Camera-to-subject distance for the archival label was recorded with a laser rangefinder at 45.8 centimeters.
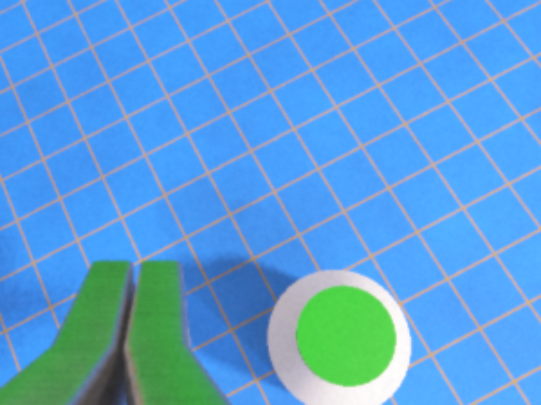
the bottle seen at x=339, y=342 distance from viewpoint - 19.1 centimeters
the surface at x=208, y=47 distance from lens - 33.2 centimeters
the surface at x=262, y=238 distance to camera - 30.3 centimeters
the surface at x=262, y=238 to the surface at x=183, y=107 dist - 8.4 centimeters
